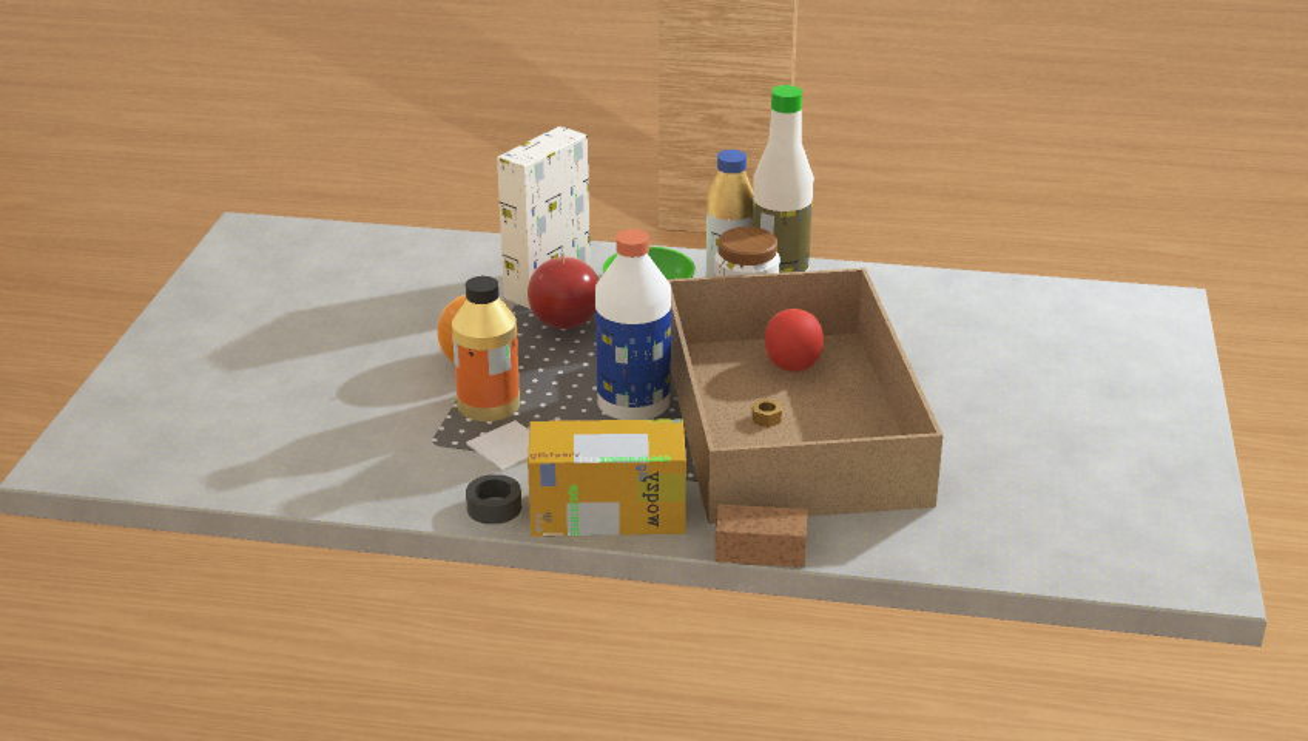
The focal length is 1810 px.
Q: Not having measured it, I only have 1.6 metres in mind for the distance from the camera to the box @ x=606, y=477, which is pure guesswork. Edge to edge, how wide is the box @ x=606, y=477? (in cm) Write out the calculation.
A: Depth ≈ 150.4 cm
Edge pixels: (529, 478), (685, 476)
Size in the image = √((685 − 529)² + (478 − 476)²) = 156 px
Real size = depth × size in the image ÷ focal length = 150.4 × 156 ÷ 1810 = 13.0 cm
